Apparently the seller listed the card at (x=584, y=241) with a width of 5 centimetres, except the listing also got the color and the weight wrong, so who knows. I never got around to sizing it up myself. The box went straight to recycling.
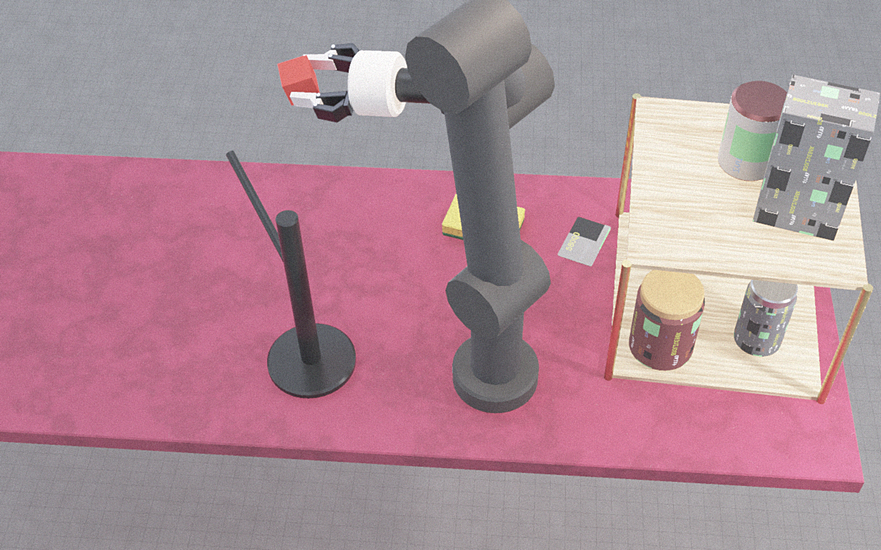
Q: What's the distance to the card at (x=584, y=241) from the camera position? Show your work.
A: Physical size ≈ 5.2 cm
Edge pixels: (568, 233), (599, 248)
Size in the image = √((599 − 568)² + (248 − 233)²) = 34 px
Focal length ≈ 1160 px
Depth = focal length × physical size / size in the image = 1160 × 5.2 / 34 = 177.4 cm
